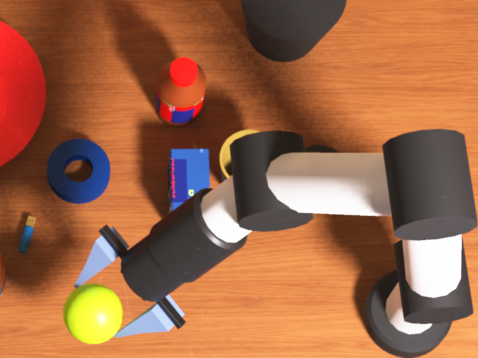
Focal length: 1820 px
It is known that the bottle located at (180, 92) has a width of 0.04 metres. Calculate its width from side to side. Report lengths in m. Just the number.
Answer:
0.04
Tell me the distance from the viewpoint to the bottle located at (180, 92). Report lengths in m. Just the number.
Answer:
1.51
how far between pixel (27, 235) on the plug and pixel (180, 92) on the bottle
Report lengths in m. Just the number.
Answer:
0.18
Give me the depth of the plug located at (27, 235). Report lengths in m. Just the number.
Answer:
1.53
